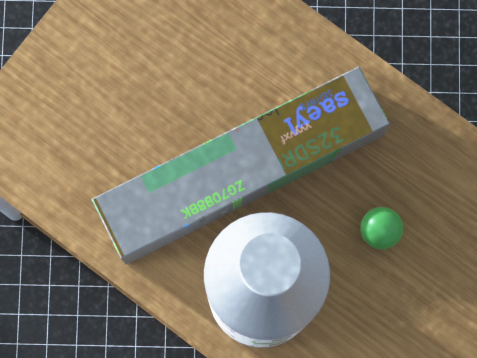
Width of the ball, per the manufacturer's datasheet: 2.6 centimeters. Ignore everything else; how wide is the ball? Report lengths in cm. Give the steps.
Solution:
Actual size = 2.6 cm, as given
No estimate is needed, so the answer is 2.6 cm.
